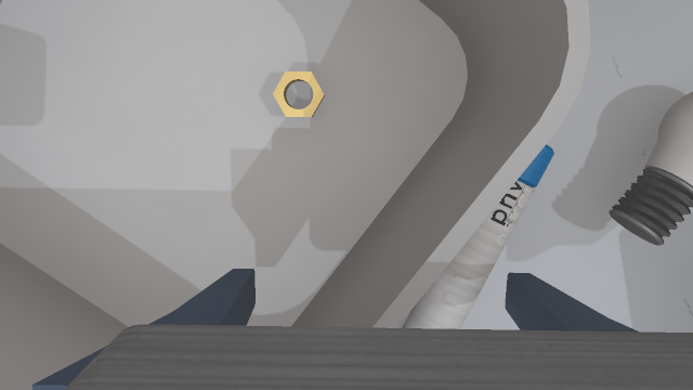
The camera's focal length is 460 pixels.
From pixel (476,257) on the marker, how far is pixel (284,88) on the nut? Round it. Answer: 7 cm
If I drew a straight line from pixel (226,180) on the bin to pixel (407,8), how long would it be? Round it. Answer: 8 cm
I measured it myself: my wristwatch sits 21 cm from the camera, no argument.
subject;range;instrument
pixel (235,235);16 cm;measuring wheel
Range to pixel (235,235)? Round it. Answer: 16 cm
